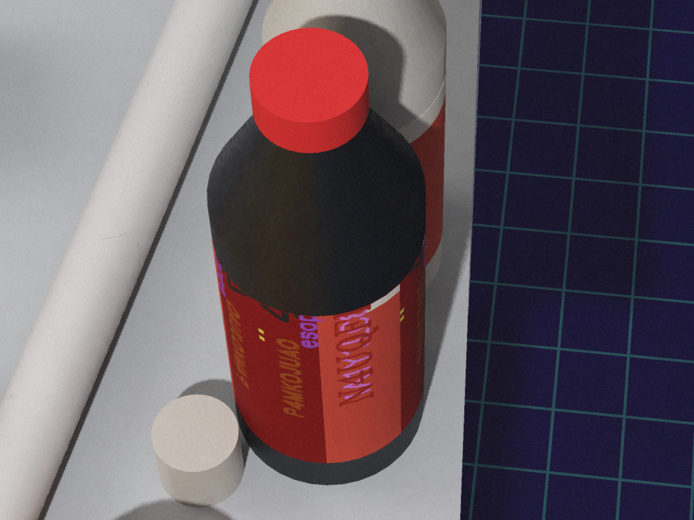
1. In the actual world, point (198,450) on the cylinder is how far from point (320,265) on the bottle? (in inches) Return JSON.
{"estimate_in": 4.2}
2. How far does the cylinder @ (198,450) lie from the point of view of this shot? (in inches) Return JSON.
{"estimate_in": 25.8}
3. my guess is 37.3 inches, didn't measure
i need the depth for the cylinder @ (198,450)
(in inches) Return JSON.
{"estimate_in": 25.8}
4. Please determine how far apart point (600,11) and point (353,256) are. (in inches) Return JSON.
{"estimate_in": 56.3}
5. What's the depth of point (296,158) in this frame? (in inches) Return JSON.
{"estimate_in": 21.9}
